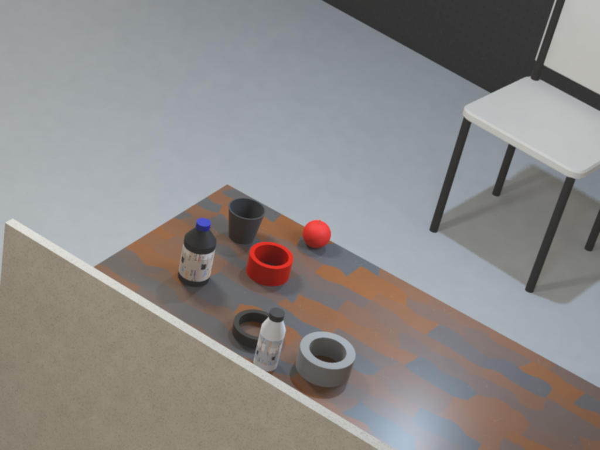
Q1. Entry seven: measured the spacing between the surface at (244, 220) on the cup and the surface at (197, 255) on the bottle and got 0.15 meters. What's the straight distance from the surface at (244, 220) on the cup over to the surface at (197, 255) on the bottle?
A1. 0.15 meters

